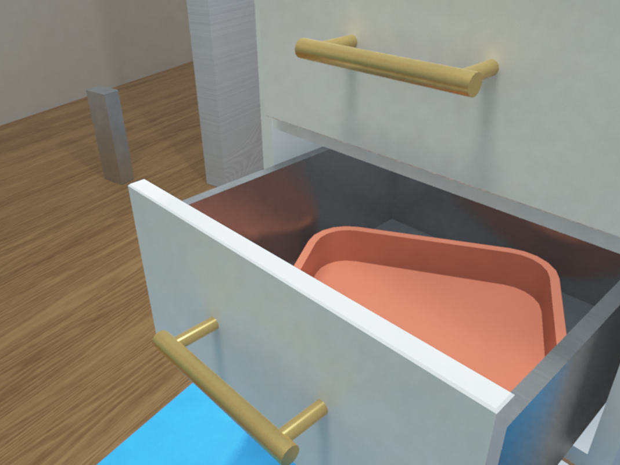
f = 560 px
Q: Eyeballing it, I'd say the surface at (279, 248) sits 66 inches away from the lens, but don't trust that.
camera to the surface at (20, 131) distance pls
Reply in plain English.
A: Its depth is about 122.7 inches.
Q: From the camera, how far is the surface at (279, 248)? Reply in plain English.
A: It's 17.8 inches away.
